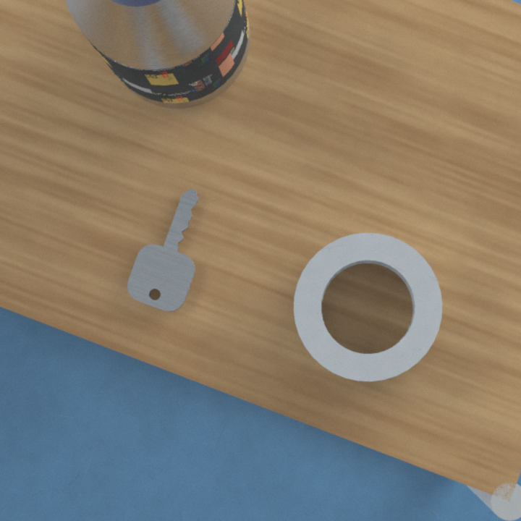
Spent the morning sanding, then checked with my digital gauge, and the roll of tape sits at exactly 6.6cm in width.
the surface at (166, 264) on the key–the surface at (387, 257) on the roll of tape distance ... 10.3cm
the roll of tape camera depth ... 85.2cm
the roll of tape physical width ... 6.6cm
